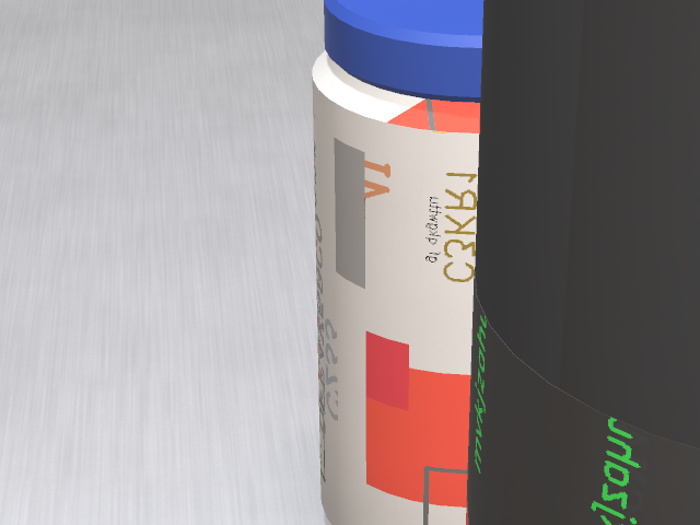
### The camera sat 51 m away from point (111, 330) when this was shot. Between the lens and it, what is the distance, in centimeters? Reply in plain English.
51 m can't be right. It looks like about 50.9 centimeters.

